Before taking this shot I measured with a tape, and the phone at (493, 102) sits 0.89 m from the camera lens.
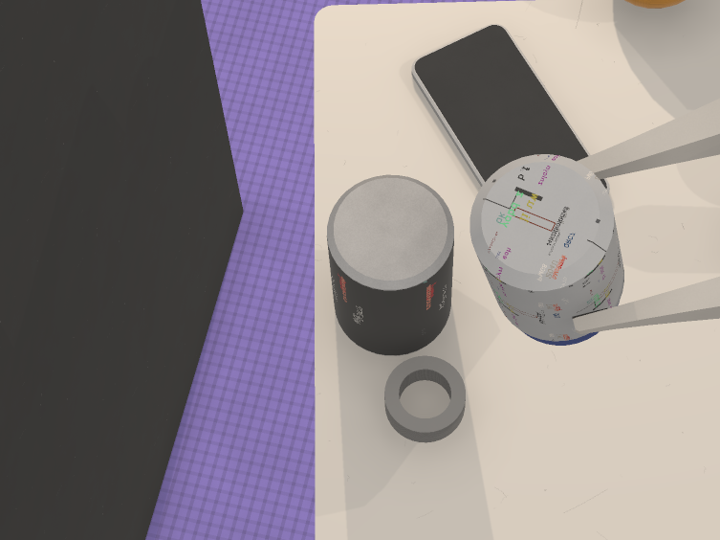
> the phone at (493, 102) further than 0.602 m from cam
Yes
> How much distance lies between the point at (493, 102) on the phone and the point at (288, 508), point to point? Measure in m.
About 0.648 m
